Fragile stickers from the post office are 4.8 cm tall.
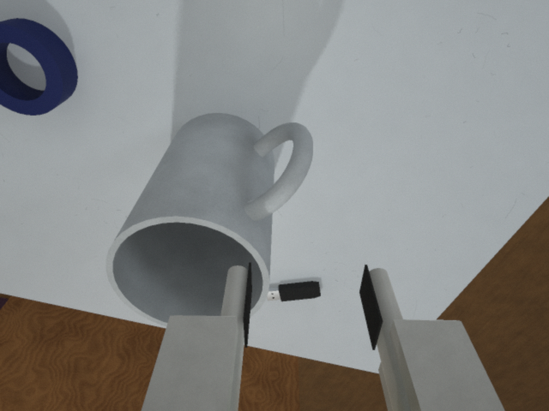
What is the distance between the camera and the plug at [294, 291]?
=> 32.3 cm
